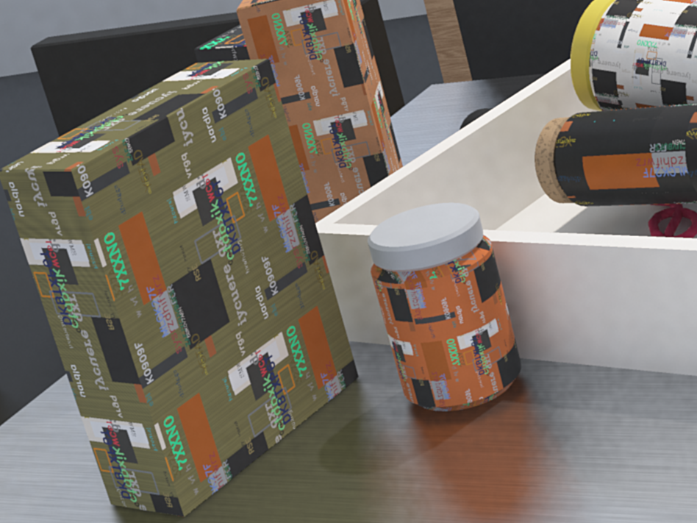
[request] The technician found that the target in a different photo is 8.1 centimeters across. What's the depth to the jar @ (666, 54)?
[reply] About 115.2 centimeters from the camera.
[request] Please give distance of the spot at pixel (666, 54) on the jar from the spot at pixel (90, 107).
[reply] It's about 247 centimeters.
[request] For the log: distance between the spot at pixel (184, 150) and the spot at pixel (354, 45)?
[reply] roughly 25.9 centimeters
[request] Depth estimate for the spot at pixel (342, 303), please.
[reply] That's 113.9 centimeters.
